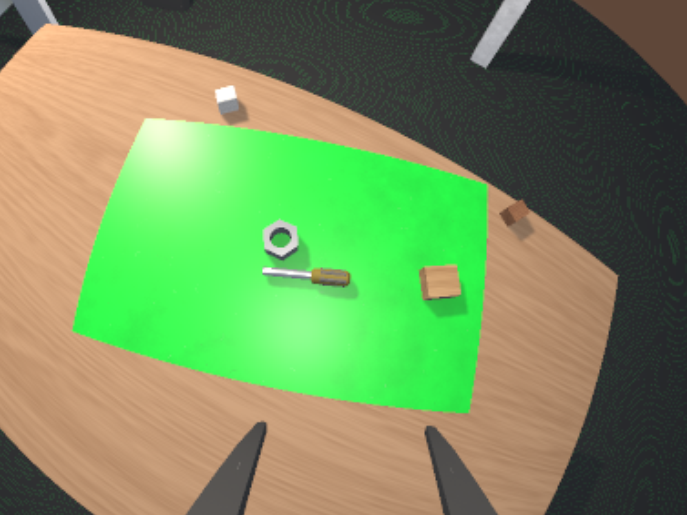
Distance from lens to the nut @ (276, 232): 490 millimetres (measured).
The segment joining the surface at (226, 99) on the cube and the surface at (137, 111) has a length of 195 millimetres.
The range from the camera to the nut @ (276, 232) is 490 millimetres.
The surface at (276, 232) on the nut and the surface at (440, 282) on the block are 251 millimetres apart.
